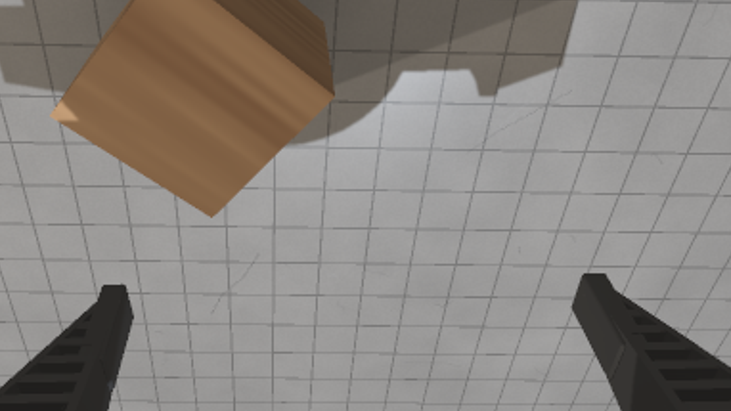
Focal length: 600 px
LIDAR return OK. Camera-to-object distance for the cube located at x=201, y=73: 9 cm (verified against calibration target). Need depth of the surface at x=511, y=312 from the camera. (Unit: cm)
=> 18
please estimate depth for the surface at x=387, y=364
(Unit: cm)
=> 19
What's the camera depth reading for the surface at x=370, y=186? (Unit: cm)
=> 15
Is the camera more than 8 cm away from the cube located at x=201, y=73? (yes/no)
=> Yes.
